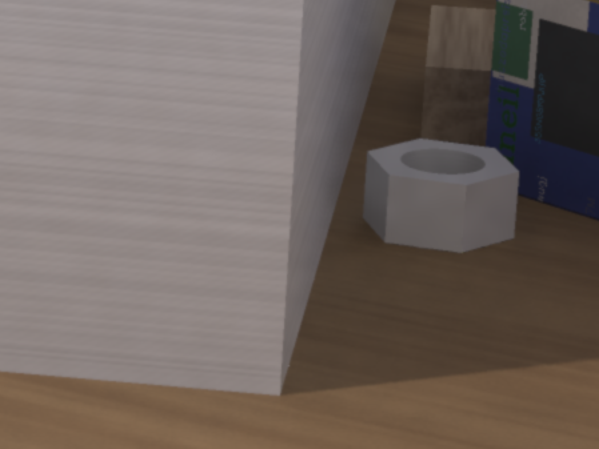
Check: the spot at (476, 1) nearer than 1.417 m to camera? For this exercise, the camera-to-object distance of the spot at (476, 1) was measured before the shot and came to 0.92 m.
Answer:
yep
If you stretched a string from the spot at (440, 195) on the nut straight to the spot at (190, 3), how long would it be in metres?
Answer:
0.108 m
